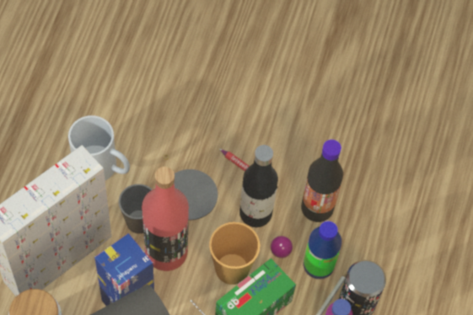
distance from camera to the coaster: 2.19 meters
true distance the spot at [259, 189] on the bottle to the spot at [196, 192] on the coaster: 0.19 meters
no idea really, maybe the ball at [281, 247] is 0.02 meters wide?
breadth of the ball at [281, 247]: 0.04 meters
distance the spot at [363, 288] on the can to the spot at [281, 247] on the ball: 0.19 meters
